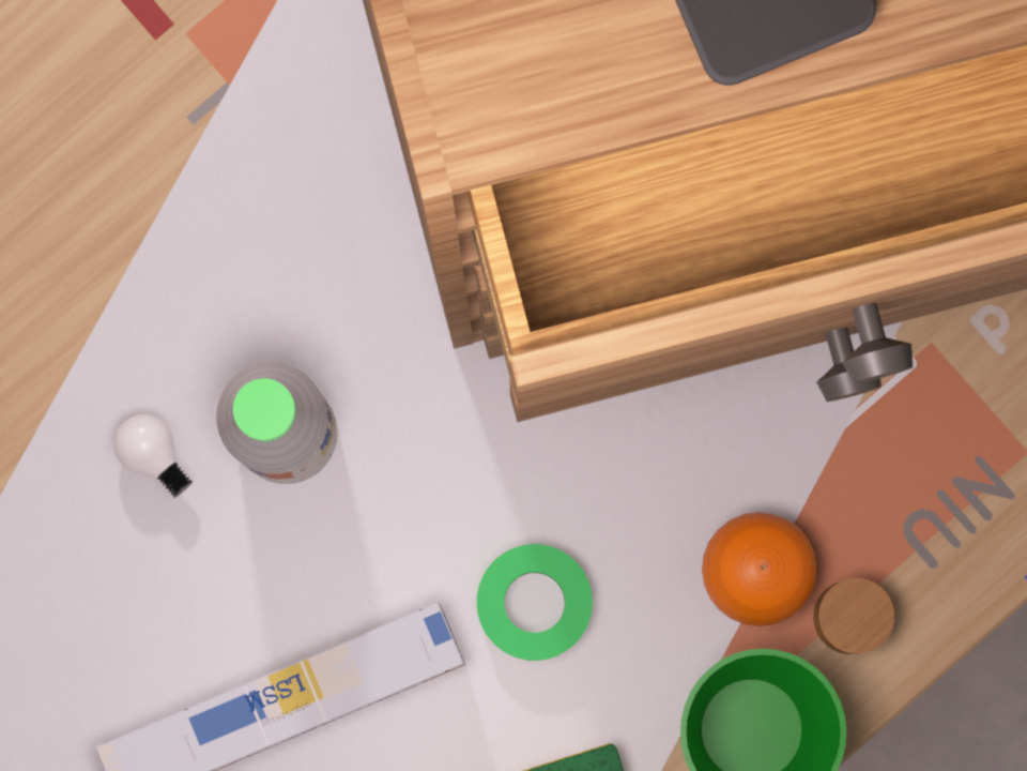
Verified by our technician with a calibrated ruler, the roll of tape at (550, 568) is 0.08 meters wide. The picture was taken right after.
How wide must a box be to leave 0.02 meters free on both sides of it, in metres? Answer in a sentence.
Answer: It works out to 0.12 meters.
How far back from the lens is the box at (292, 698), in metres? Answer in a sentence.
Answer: Measured from the camera, the box at (292, 698) is 2.2 meters away.
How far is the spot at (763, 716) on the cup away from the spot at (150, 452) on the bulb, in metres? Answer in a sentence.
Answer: The 3D distance between the spot at (763, 716) on the cup and the spot at (150, 452) on the bulb comes to 0.46 meters.
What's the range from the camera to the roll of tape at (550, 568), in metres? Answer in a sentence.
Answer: Along the camera's viewing axis, the roll of tape at (550, 568) is 2.24 meters out.
